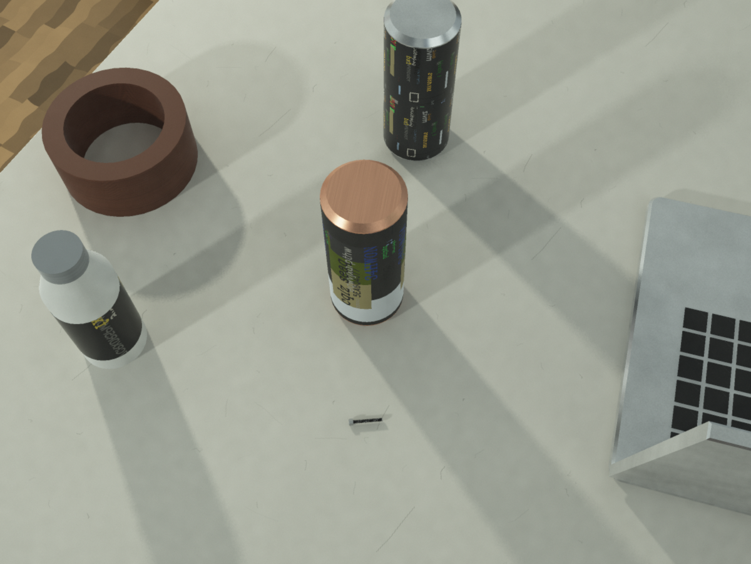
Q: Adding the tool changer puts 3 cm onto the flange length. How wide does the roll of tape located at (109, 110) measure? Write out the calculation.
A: Distance from the camera ≈ 63.6 cm
Edge pixels: (54, 164), (188, 120)
Span in the image = √((188 - 54)² + (164 - 120)²) = 141 px
Focal length ≈ 850 px
Actual span = distance from the camera × span in the image / focal length = 63.6 × 141 / 850 = 10.6 cm
